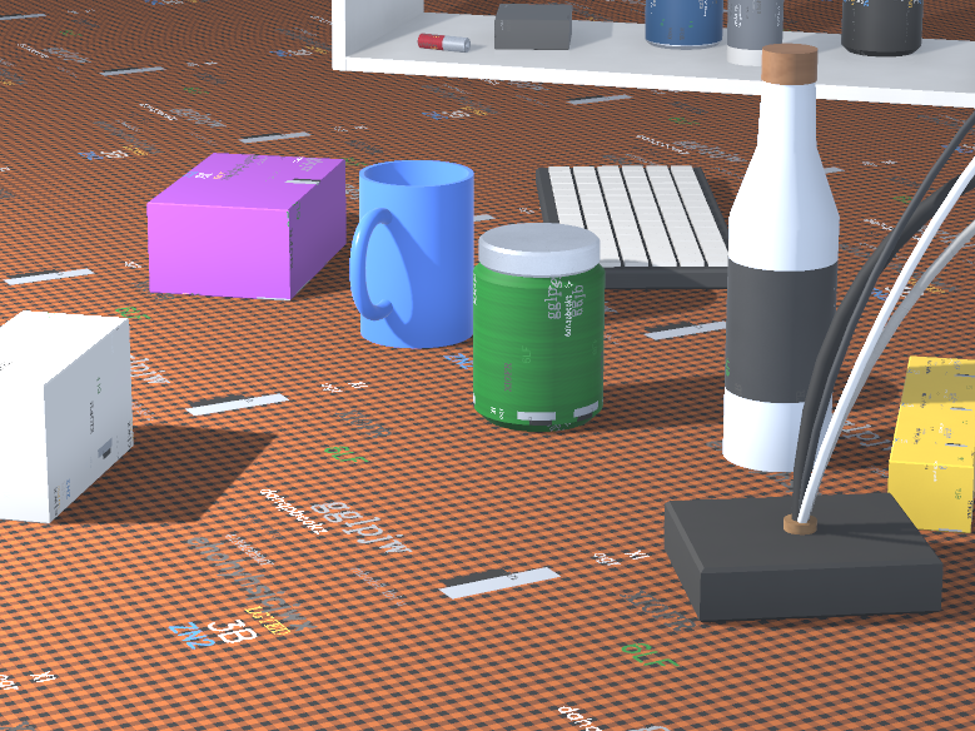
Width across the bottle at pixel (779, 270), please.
0.06 m
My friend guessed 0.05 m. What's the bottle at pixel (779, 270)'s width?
0.06 m
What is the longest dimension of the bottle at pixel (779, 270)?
0.24 m
